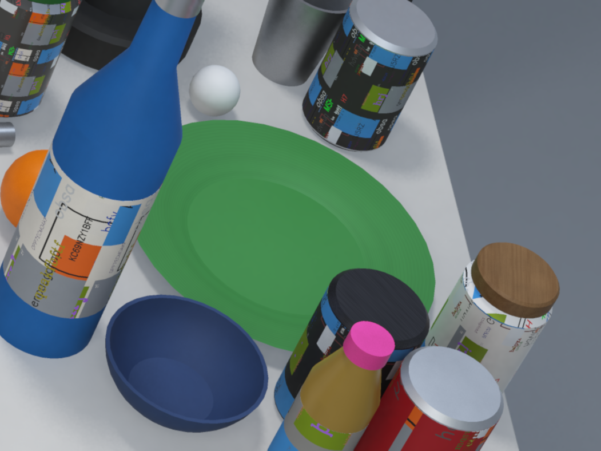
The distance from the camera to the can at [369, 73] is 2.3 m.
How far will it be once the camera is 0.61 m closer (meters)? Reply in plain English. It works out to 1.69 m.
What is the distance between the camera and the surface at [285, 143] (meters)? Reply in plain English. The camera depth at the surface at [285, 143] is 2.31 m.
